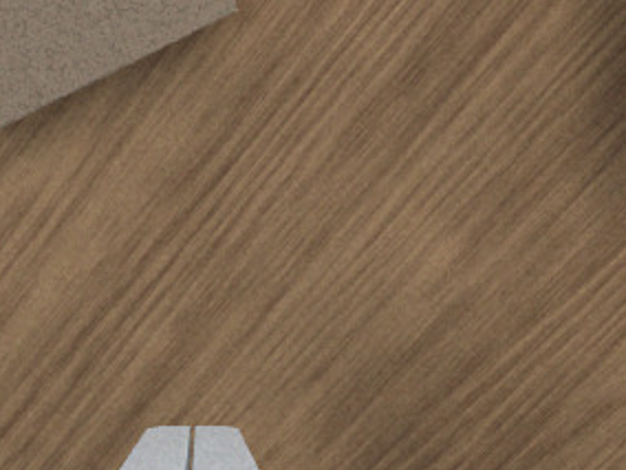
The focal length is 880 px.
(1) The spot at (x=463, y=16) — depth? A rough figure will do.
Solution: 13 inches.
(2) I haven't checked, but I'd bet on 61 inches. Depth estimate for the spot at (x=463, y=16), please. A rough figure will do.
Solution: 13 inches.
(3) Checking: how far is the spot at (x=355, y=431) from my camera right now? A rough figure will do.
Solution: 15 inches.
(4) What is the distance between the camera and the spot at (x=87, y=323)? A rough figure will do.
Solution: 14 inches.
